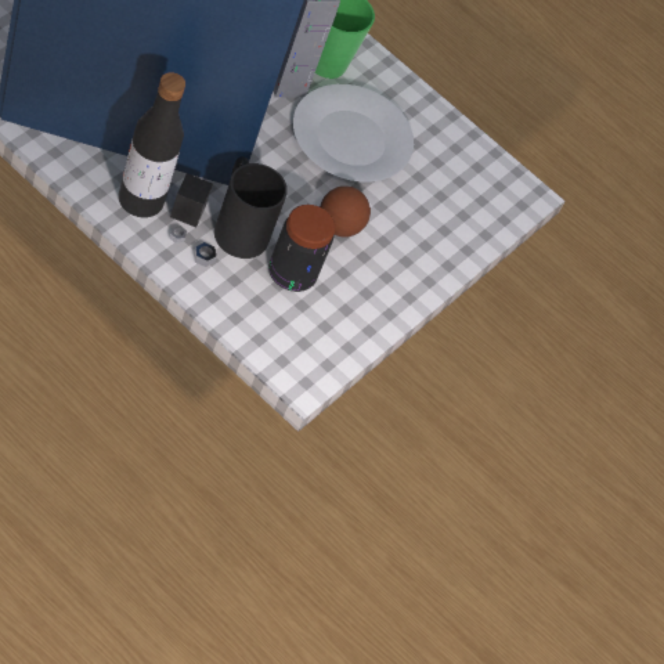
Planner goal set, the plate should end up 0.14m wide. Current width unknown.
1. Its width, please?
0.16m
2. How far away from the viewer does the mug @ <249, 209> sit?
2.39m
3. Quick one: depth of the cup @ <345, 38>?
2.6m
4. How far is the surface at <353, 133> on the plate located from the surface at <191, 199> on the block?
0.3m
